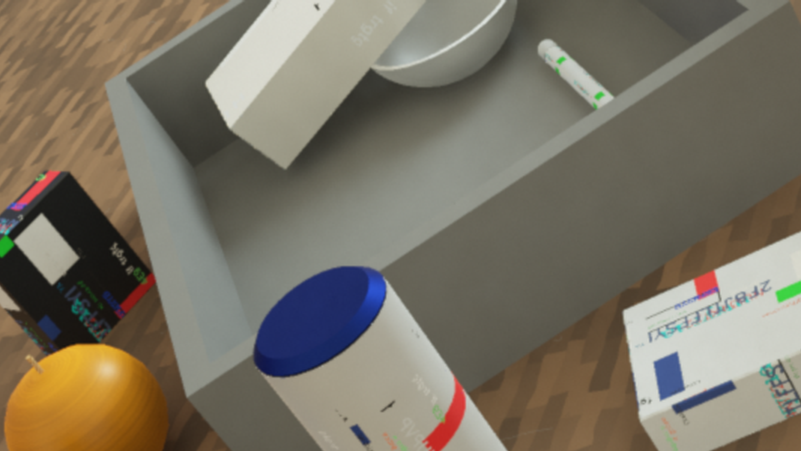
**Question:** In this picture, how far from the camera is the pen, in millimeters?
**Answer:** 867 mm.

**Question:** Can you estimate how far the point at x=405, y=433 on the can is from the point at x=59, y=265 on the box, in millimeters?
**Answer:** 419 mm.

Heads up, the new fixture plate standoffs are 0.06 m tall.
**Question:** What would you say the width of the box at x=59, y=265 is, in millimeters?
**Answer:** 88 mm.

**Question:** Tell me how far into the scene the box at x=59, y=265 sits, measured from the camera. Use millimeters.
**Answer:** 912 mm.

